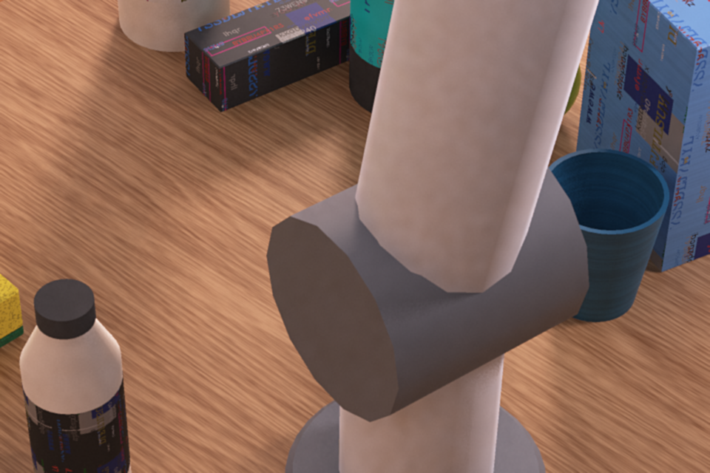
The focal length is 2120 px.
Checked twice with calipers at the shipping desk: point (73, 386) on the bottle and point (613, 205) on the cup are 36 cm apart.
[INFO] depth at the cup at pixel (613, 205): 125 cm
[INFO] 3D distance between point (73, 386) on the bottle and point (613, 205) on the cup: 36 cm
